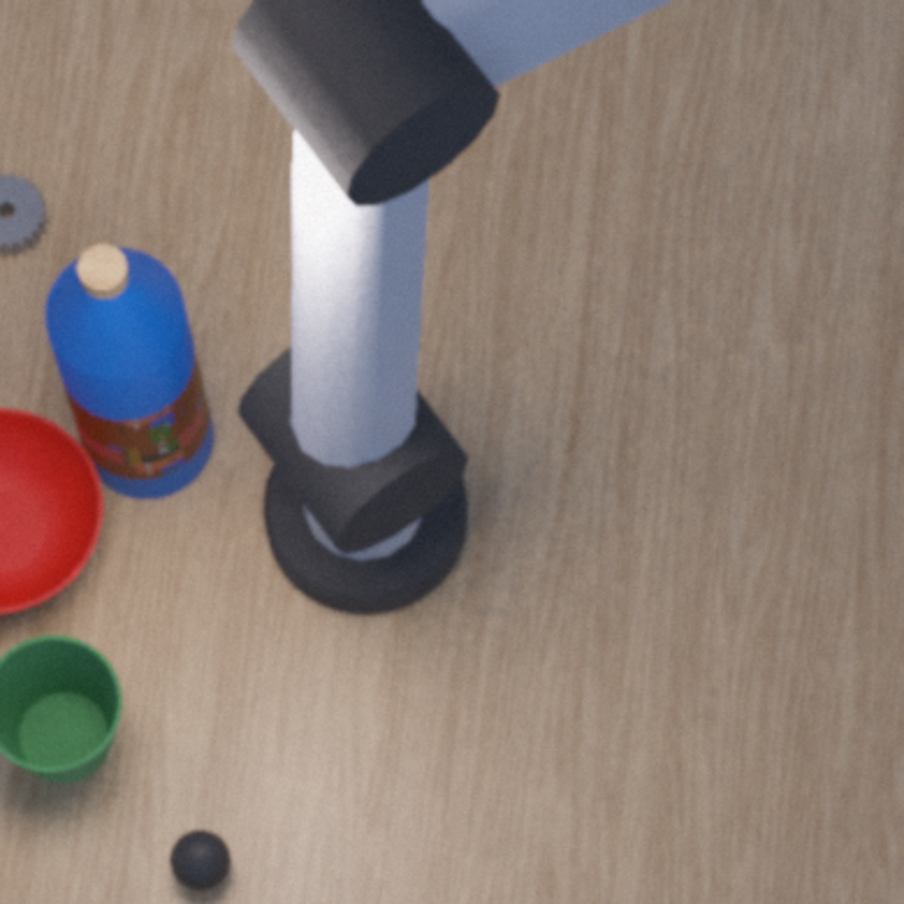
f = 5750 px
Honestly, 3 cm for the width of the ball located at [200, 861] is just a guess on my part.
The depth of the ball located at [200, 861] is 368 cm.
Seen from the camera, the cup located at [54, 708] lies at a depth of 375 cm.
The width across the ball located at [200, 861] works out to 4 cm.
